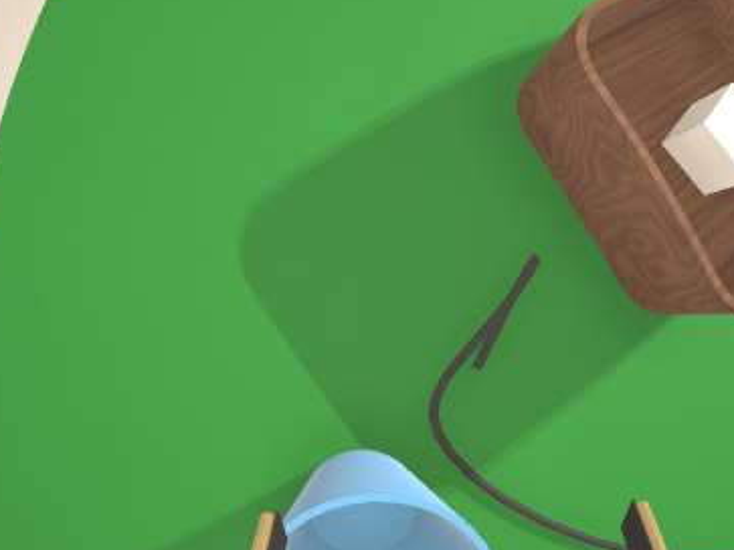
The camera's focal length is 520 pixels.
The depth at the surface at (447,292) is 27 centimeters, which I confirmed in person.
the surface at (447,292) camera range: 27 centimeters
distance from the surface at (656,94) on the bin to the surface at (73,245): 36 centimeters
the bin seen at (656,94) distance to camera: 28 centimeters
